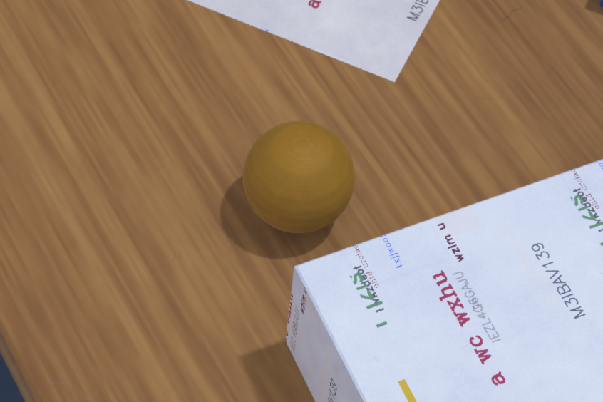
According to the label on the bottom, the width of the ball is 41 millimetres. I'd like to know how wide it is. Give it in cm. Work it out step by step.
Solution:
True span = 4.1 cm (given)
There's nothing to calculate: the width is 4.1 cm.
